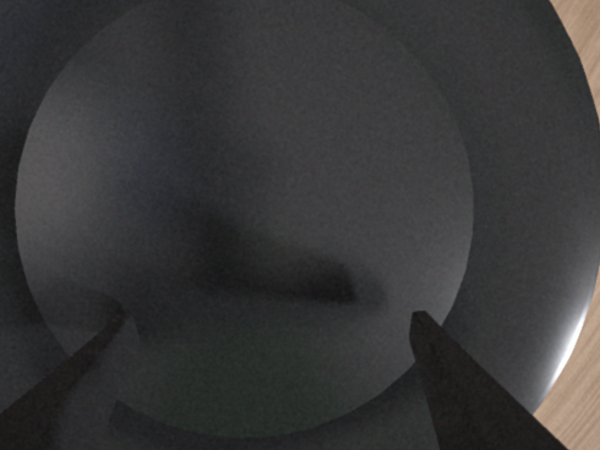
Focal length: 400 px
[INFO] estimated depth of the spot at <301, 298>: 10.6 cm
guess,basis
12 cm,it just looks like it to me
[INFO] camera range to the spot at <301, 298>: 10.6 cm
